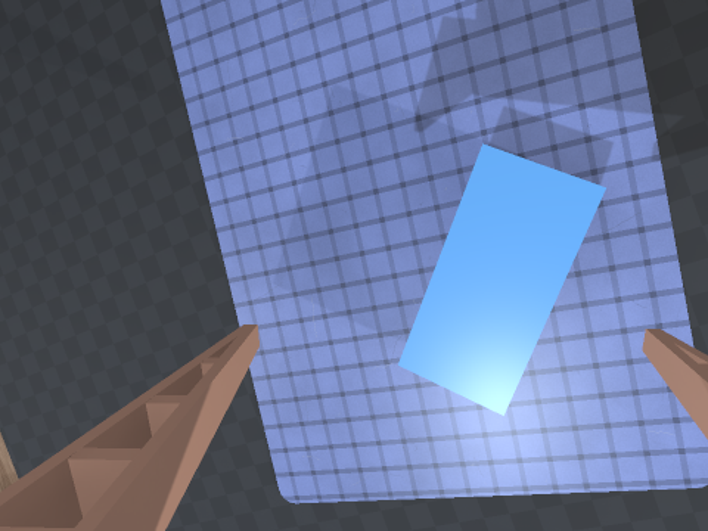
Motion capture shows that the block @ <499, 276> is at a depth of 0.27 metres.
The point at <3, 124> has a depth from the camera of 0.466 metres.
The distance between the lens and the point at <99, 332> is 0.457 metres.
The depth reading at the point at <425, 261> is 0.338 metres.
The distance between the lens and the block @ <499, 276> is 0.27 metres.
